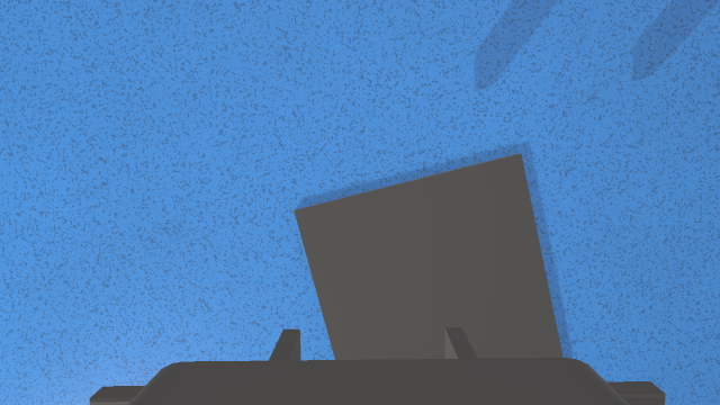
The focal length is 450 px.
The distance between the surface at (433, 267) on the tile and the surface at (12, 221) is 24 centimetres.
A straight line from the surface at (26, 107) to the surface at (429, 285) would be 24.4 centimetres long.
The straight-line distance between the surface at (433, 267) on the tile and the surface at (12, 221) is 24 centimetres.
